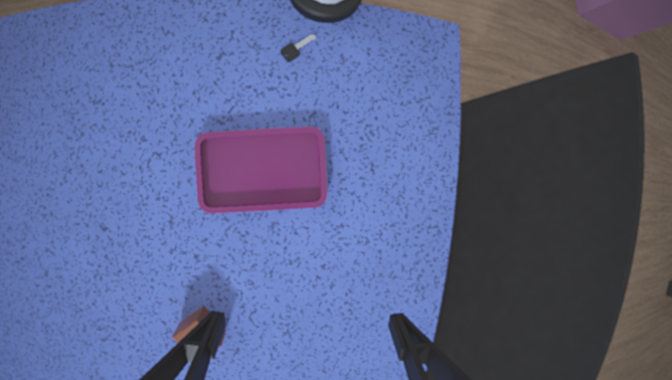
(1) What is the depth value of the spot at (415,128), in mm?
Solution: ~376 mm
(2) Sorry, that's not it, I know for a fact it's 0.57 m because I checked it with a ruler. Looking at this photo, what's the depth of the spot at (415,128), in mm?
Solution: 570 mm
